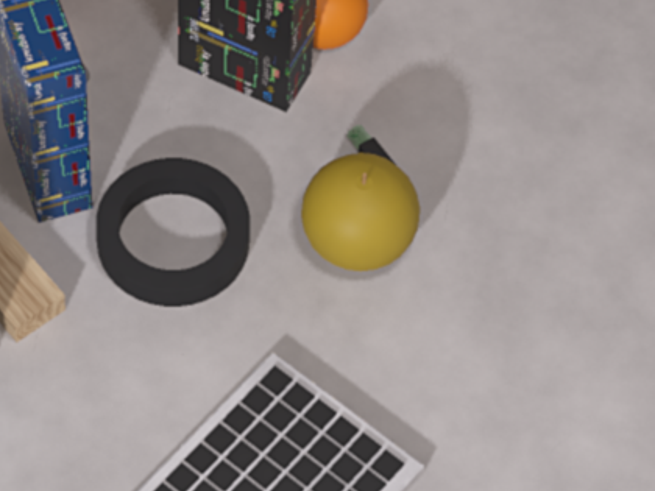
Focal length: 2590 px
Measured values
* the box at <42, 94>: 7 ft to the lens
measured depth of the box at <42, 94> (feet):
7
